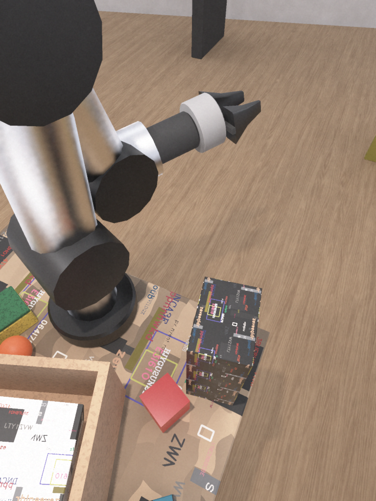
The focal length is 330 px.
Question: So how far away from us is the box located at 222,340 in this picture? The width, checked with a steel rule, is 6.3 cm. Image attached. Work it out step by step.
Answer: Physical size ≈ 6.3 cm (as stated)
Edges: (190, 335), (254, 348)
Size in the image = √((254 - 190)² + (348 - 335)²) = 65 px
Depth = focal length × physical size / size in the image = 330 × 6.3 / 65 = 32.0 cm
